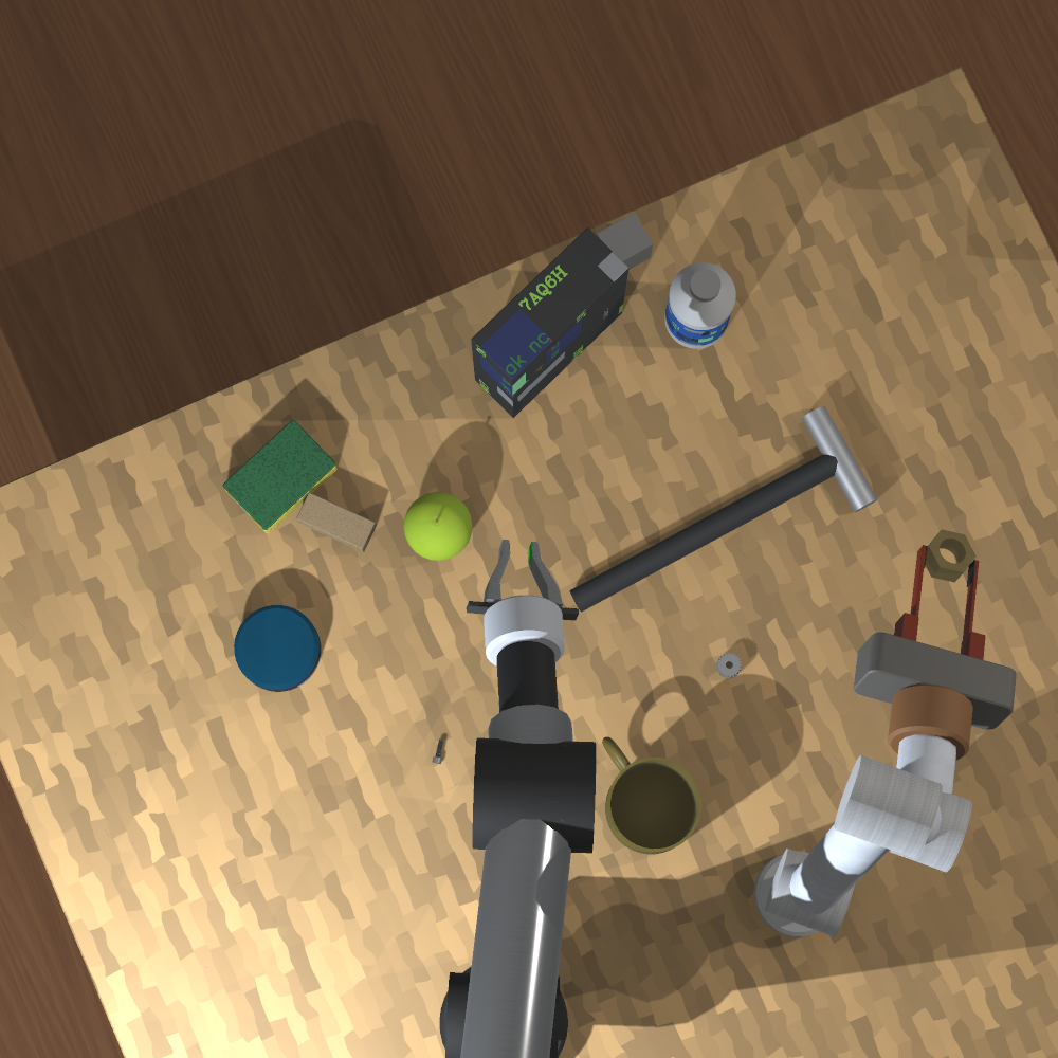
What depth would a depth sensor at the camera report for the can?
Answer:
roughly 2.61m
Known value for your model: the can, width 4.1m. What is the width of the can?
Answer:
4.1m can't be right. It looks like about 0.09m.
